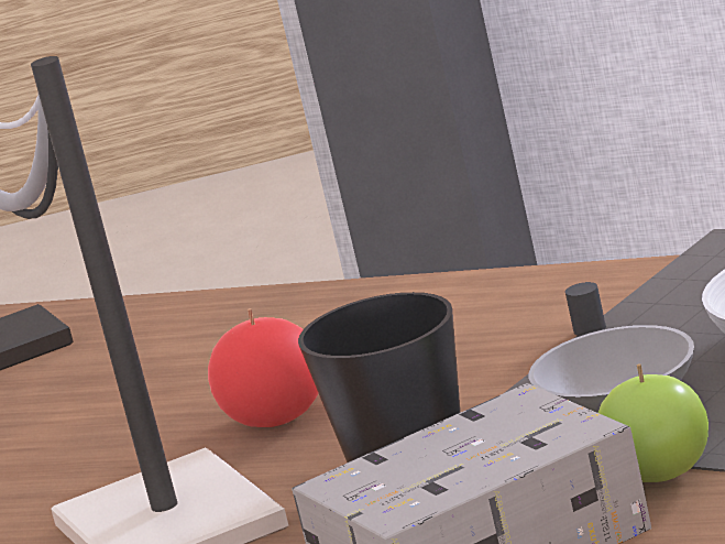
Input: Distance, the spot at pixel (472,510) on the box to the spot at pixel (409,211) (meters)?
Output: 2.22
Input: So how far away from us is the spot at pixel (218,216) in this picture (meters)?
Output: 5.24
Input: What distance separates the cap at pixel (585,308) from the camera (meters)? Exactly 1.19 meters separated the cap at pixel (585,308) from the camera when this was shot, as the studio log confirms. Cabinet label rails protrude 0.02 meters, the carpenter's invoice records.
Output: 1.19
